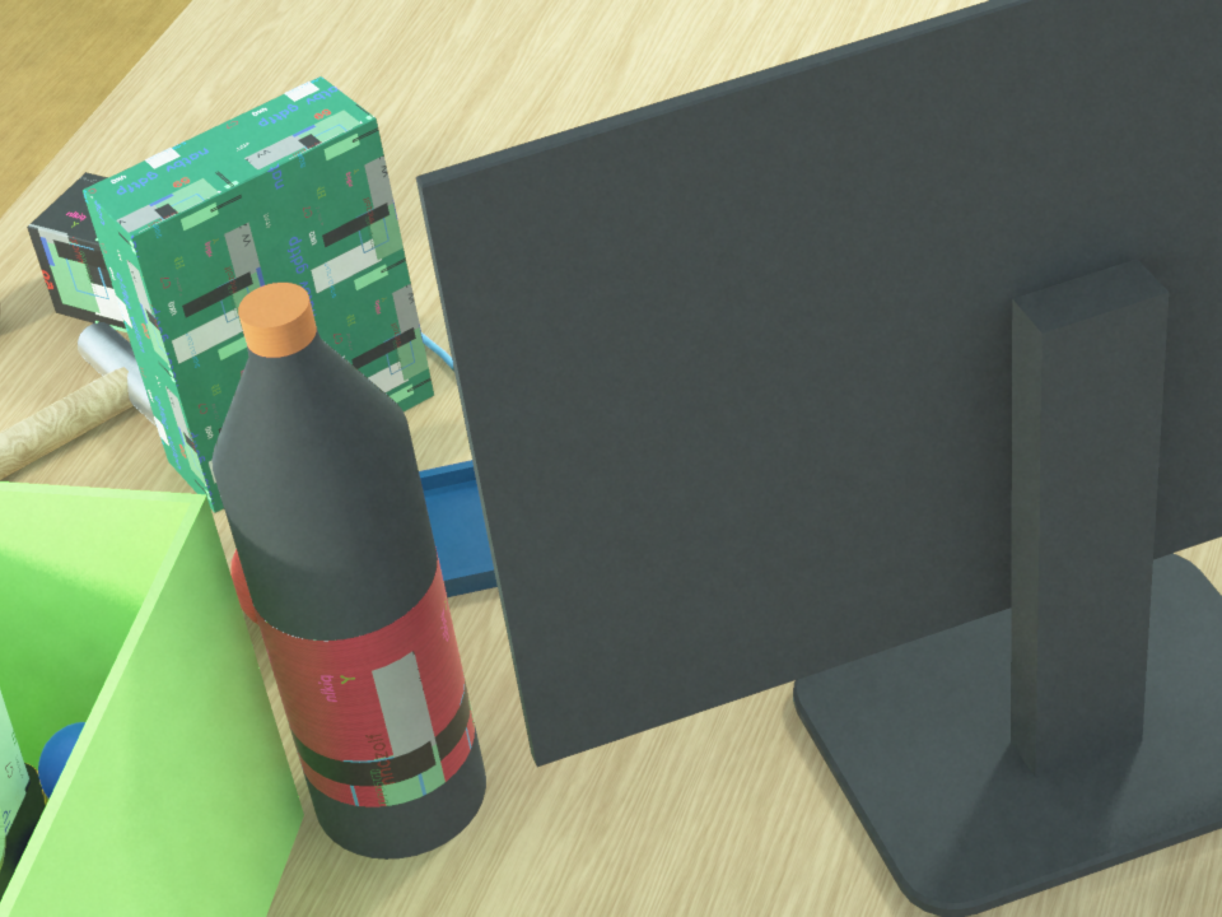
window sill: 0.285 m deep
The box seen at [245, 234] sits 1.256 m from the camera.
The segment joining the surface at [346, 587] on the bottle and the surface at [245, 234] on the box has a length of 0.307 m.
